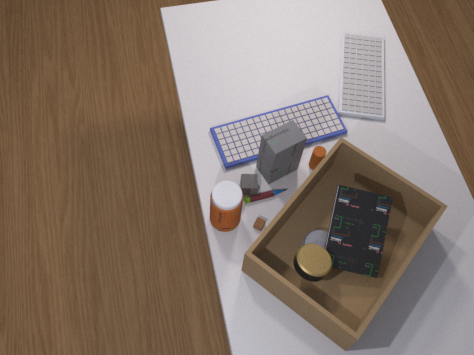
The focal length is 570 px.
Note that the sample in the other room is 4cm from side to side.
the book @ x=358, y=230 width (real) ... 14cm
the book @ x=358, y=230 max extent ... 20cm
